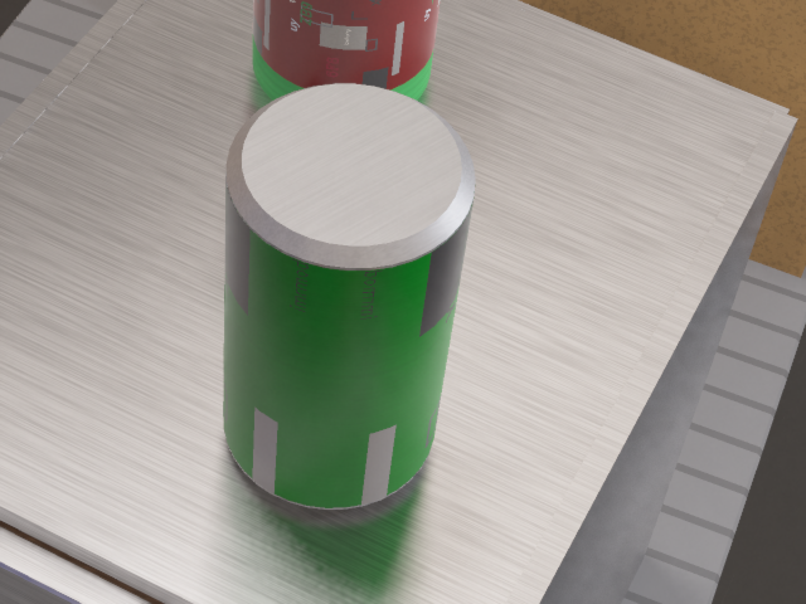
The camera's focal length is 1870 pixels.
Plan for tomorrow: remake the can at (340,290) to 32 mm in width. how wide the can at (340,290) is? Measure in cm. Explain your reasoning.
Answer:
Depth ≈ 51.5 cm
Opposite edges: (224, 295), (455, 298)
Span in the image = √((455 − 224)² + (298 − 295)²) = 231 px
True span = depth × span in the image / focal length = 51.5 × 231 / 1870 = 6.4 cm
